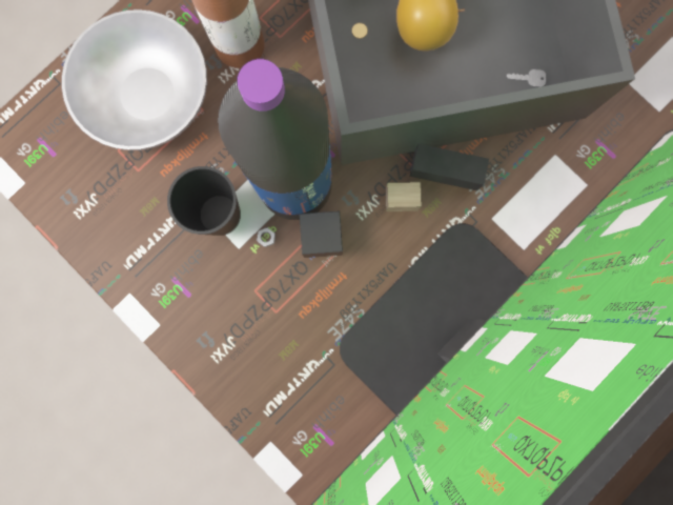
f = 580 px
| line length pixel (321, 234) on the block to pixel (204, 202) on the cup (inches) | 5.9 |
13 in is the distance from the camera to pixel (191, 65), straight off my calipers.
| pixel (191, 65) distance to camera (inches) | 13 |
